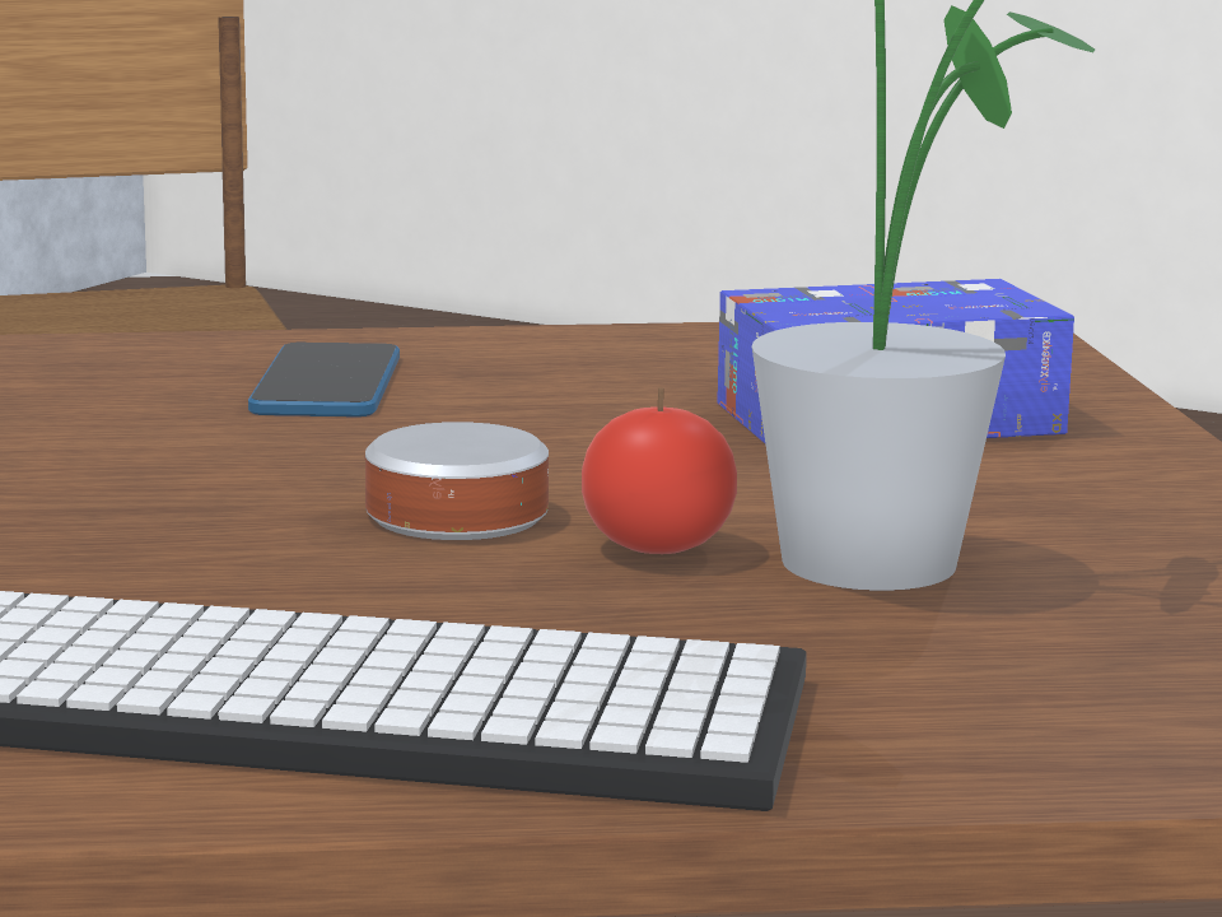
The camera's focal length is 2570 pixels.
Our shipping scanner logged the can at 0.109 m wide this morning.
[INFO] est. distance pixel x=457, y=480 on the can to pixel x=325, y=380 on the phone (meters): 0.376
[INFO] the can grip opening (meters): 0.109
